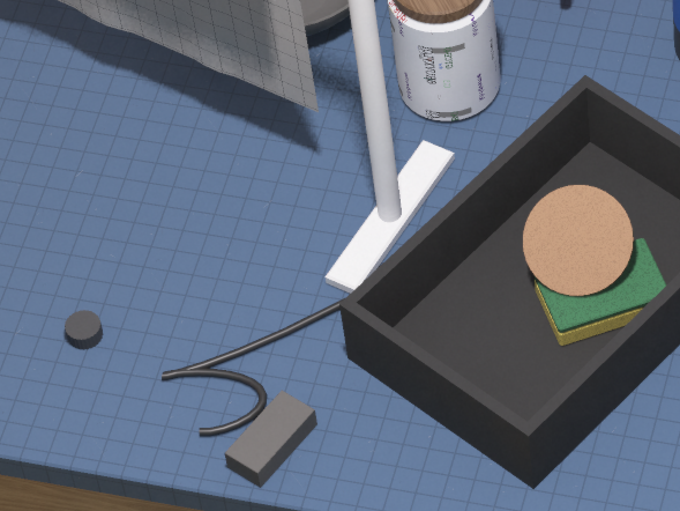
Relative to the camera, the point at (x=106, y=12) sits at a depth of 10.6 ft.
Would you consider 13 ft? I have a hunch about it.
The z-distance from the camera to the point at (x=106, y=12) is 10.6 ft.
